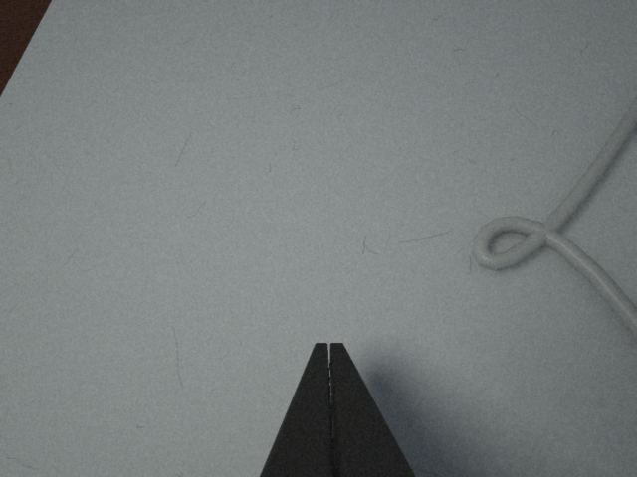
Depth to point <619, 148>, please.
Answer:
165 mm.
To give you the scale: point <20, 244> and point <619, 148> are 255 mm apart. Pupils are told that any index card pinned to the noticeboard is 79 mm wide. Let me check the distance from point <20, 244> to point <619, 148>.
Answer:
255 mm.
